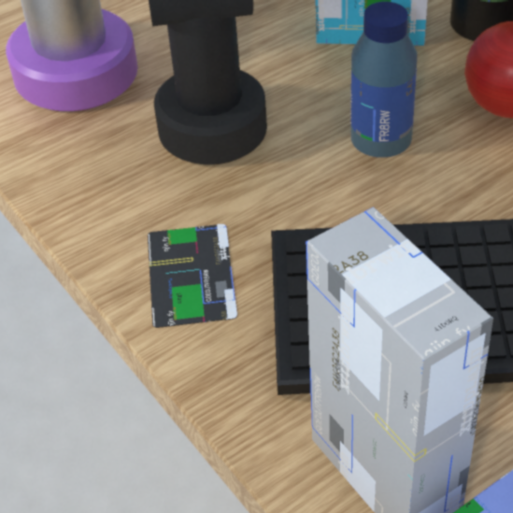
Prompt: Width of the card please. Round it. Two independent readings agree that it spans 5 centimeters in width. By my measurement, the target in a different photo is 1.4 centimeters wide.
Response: 5 centimeters

